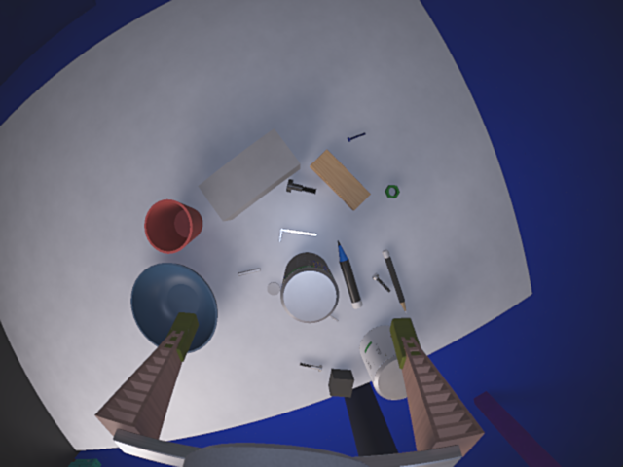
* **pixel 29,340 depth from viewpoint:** 0.446 meters
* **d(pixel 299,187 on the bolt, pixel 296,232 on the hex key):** 0.065 meters
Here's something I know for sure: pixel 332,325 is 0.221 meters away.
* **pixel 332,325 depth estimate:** 0.221 meters
